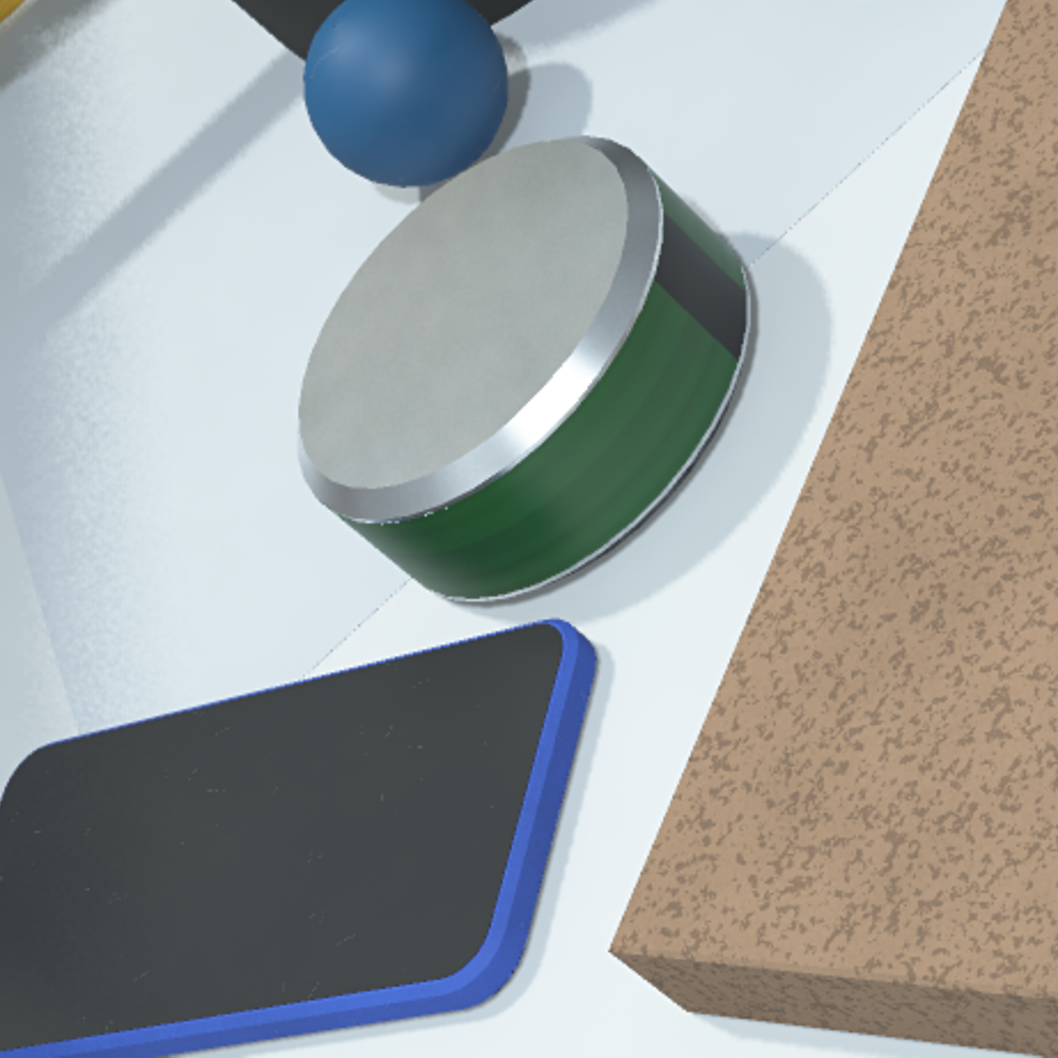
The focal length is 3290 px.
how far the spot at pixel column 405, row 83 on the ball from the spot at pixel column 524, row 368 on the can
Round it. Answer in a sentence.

Between the spot at pixel column 405, row 83 on the ball and the spot at pixel column 524, row 368 on the can, the distance is 4 in.

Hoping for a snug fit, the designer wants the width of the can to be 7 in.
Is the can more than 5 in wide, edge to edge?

No

